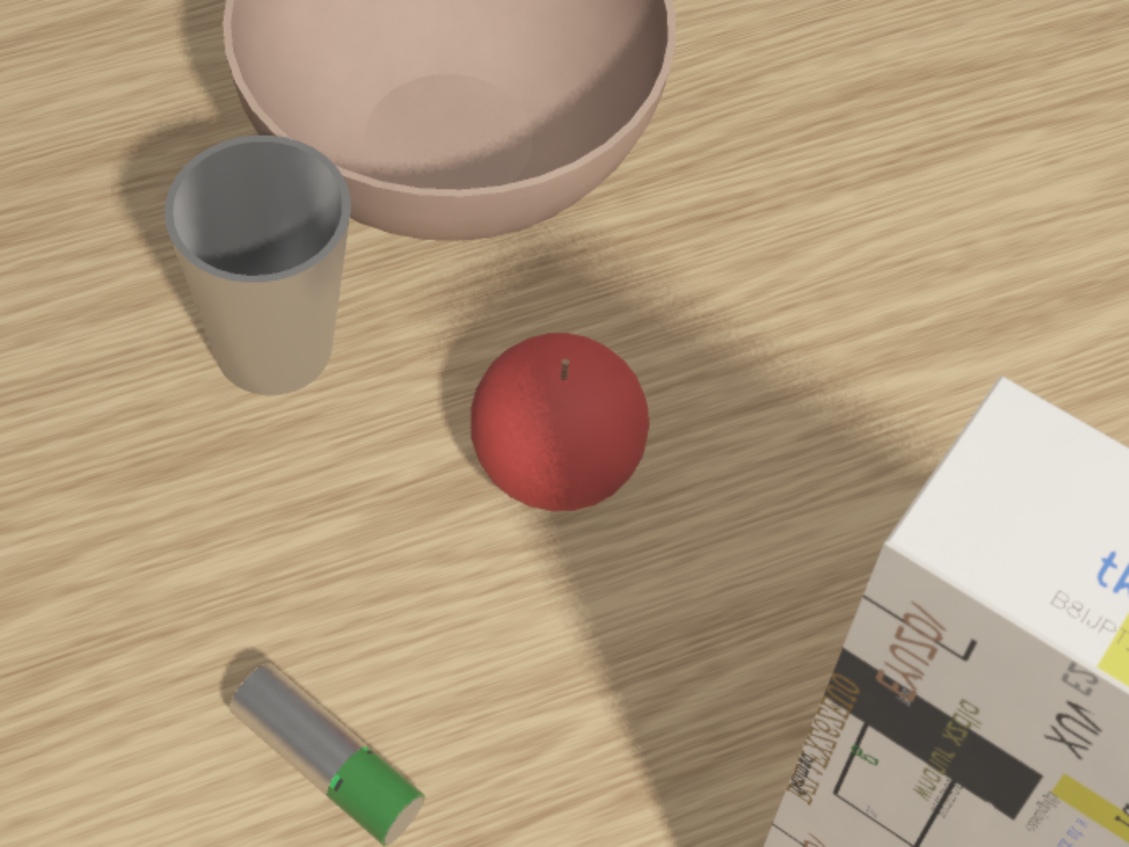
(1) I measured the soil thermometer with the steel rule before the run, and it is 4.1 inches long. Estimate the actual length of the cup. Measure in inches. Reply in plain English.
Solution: It's about 3.9 inches long.
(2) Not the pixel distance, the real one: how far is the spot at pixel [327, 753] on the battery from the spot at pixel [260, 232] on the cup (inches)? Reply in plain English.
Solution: Somewhere around 7.9 inches.
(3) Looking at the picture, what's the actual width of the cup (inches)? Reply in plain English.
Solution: About 2.2 inches across.
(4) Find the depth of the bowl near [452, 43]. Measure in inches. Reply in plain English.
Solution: The bowl near [452, 43] sits about 33.4 inches away.
